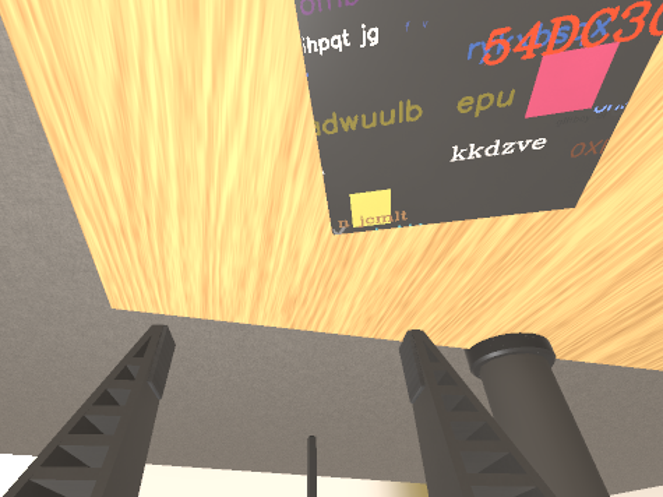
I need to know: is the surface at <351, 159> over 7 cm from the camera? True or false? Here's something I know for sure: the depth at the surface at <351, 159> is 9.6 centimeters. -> True.
